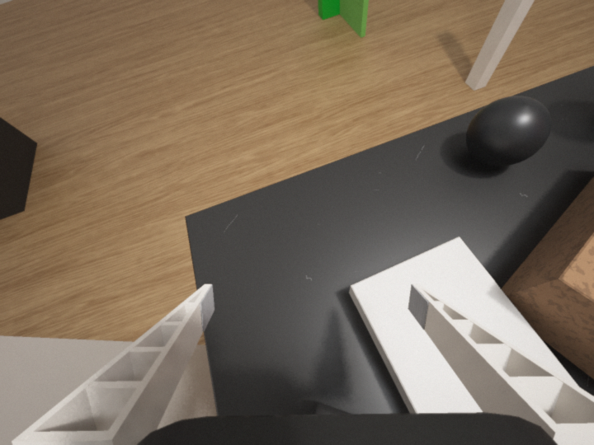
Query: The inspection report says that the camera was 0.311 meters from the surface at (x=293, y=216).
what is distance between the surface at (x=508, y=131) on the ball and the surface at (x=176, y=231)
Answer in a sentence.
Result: It comes to 1.664 meters.
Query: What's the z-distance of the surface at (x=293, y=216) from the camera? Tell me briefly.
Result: 0.311 meters, going by the figure you gave.
